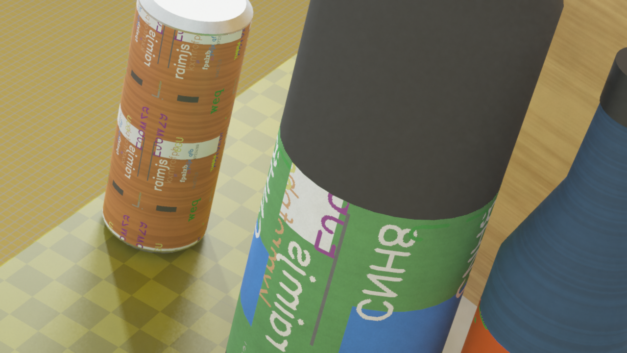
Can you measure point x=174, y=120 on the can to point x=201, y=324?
approx. 97 mm
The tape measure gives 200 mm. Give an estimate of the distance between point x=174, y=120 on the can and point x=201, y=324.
200 mm
